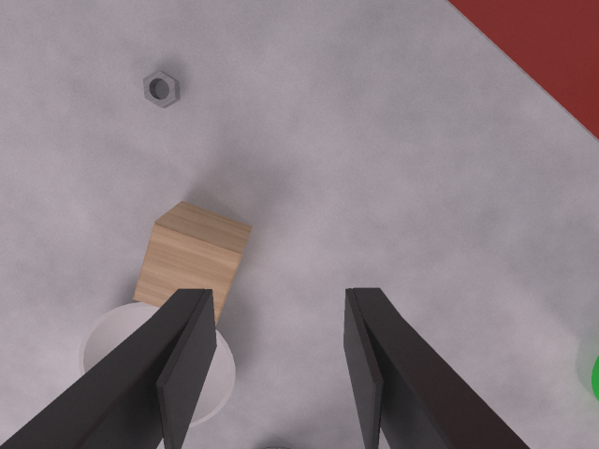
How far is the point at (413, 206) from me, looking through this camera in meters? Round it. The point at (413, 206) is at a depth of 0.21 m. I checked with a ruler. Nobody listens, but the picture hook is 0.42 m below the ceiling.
0.21 m.

